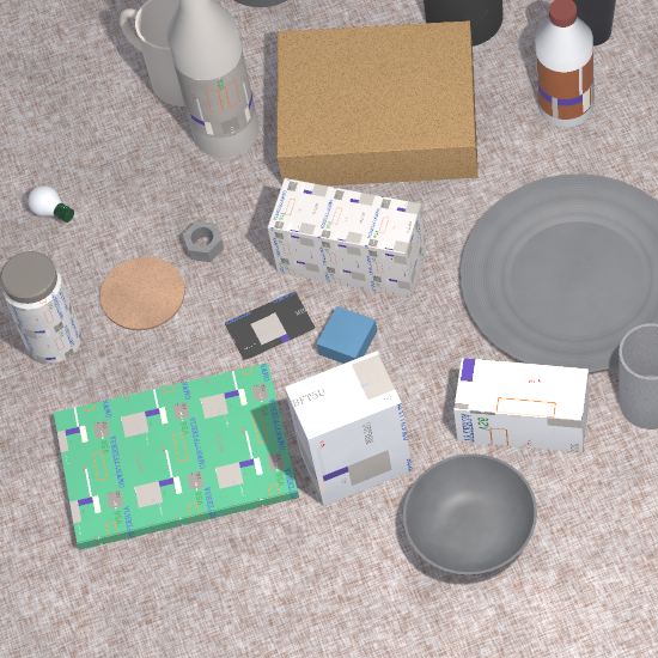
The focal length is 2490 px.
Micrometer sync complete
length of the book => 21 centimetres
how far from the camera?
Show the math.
Real size = 21.0 cm (from the question)
Endpoints: (66, 481), (283, 430)
Size in pixels = sqrt((283 - 66)^2 + (481 - 430)^2) = 223 px
Depth = focal length * real size / size in pixels = 2490 * 21.0 / 223 = 234.5 cm
